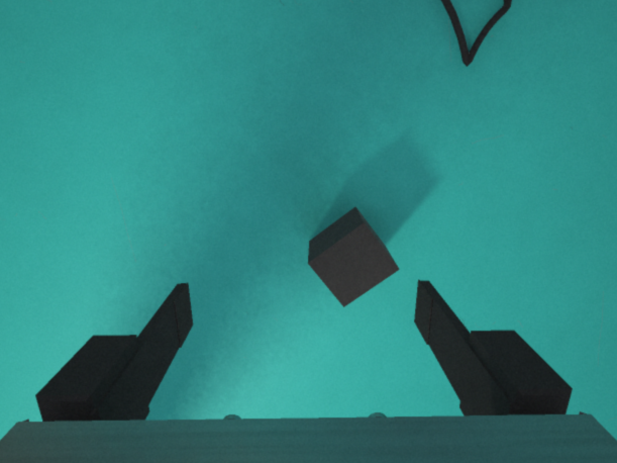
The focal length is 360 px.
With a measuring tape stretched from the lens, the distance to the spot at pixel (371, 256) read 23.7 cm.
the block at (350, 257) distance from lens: 23.7 cm
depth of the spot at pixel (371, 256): 23.7 cm
